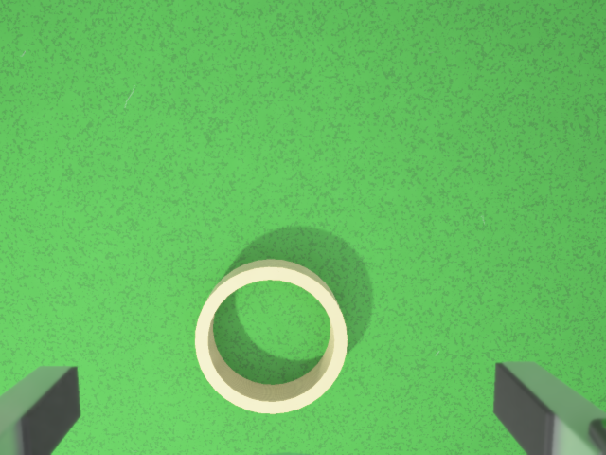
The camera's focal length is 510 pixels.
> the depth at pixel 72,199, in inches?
12.4
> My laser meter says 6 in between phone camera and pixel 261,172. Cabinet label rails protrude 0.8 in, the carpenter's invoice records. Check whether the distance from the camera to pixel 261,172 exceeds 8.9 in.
nope
